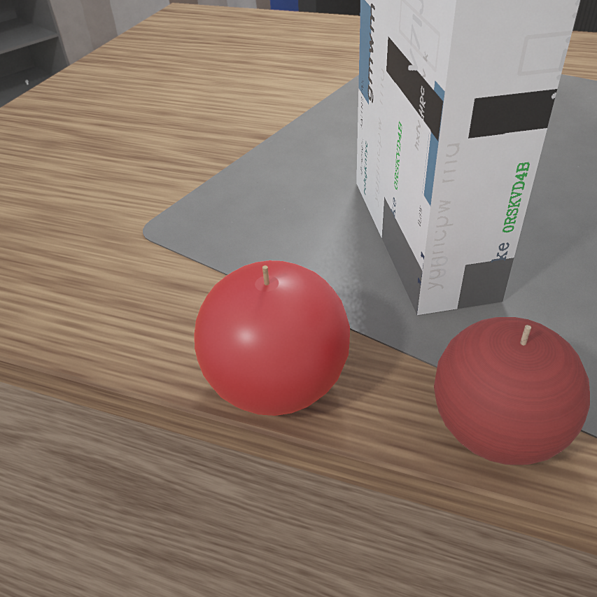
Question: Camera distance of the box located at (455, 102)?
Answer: I'd say 10.4 inches.

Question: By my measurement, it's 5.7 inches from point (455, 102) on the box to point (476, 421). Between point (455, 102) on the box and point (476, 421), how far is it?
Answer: I get 5.7 inches.

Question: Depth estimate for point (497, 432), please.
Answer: 9.7 inches.

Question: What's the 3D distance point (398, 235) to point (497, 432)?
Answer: 6.3 inches

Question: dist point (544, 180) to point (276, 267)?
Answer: Straight line: 11.2 inches.

